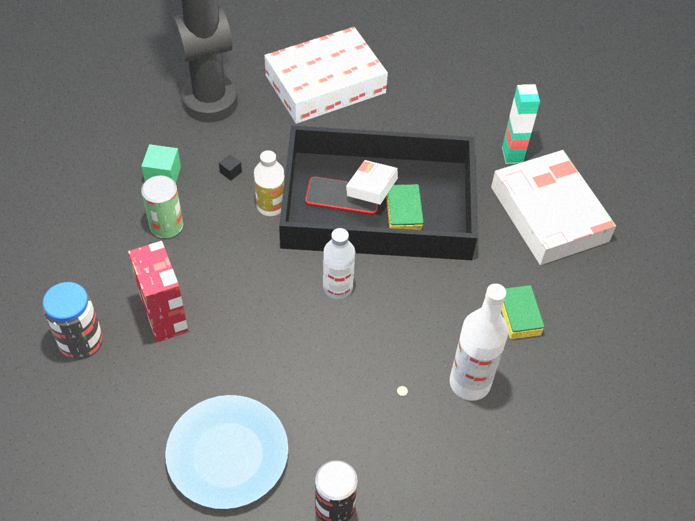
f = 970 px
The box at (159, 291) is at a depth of 166 cm.
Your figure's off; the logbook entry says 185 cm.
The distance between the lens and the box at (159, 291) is 185 cm.
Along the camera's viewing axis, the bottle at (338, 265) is 196 cm out.
